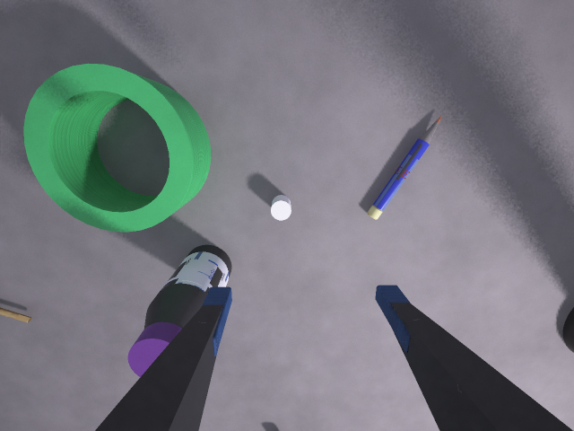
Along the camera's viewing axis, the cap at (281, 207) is 21.6 centimetres out.
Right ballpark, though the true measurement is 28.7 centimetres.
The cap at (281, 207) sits 28.7 centimetres from the camera.
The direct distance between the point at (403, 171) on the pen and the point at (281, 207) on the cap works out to 13.4 centimetres.
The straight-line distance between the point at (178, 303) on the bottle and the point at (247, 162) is 15.5 centimetres.
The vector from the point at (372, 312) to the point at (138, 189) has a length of 32.1 centimetres.
